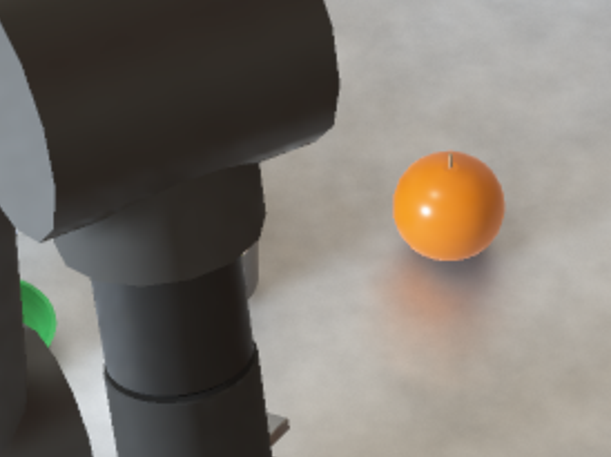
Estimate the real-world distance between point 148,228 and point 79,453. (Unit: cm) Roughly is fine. about 44cm
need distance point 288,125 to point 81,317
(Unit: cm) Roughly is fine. about 75cm
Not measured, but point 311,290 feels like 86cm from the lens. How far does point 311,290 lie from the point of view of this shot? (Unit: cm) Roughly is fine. about 170cm
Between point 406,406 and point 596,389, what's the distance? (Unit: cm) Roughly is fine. about 11cm
